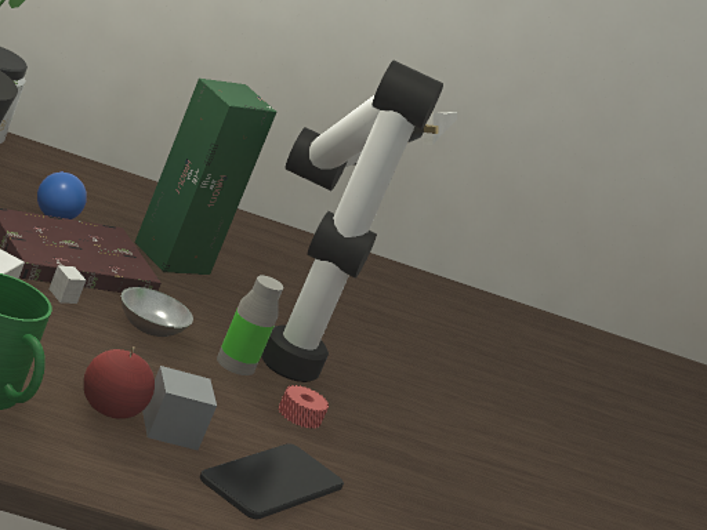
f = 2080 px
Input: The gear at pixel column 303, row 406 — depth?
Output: 2.16 metres
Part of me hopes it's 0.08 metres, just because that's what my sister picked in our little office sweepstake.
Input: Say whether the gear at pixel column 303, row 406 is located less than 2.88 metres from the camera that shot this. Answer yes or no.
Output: Yes
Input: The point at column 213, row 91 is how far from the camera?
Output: 2.33 metres
